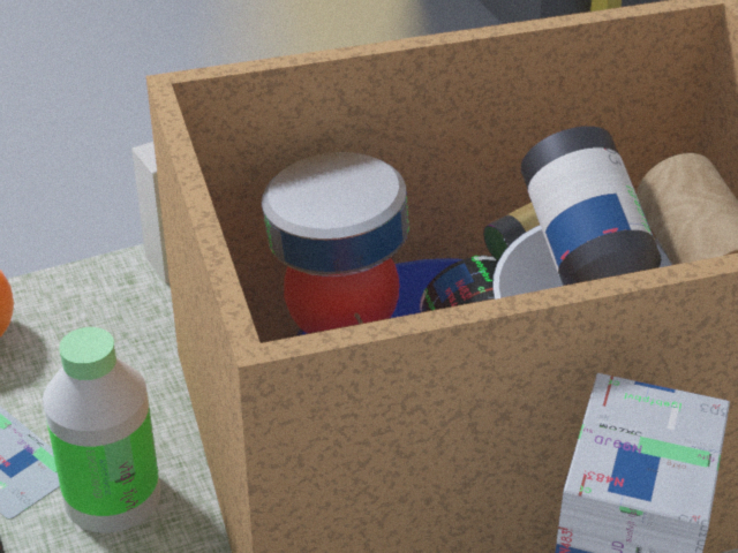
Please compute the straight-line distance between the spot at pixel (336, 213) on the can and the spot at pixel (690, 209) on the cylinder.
7.8 in
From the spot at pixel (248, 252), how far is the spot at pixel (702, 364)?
12.5 in
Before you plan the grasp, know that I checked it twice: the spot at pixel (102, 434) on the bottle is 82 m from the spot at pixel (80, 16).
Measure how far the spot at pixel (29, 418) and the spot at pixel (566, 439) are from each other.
14.7 in
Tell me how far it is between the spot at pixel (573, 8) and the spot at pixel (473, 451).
78.3 in
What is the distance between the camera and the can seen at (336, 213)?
30.9 in
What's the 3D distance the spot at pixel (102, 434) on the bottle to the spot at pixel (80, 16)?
Roughly 81.7 in. The 82 m figure must have the wrong number or unit.
